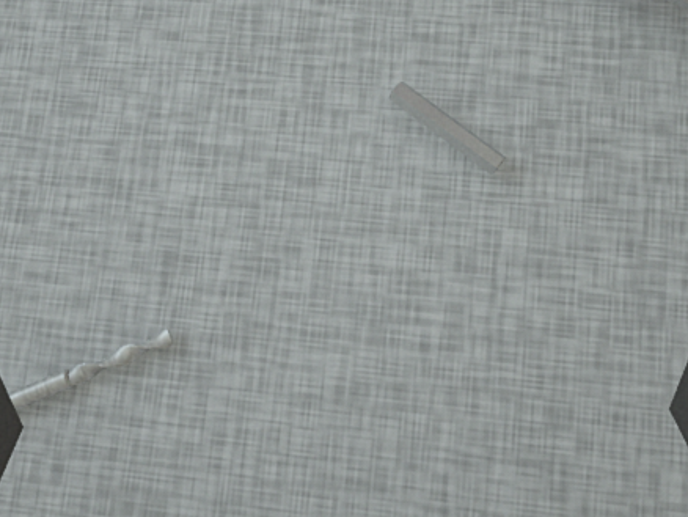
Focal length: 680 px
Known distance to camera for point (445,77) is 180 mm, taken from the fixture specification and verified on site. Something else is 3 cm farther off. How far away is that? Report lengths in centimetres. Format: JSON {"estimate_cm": 21}
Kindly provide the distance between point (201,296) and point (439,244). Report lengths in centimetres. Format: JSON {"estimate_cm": 6.2}
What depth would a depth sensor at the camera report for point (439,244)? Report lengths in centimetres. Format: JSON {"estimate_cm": 17.5}
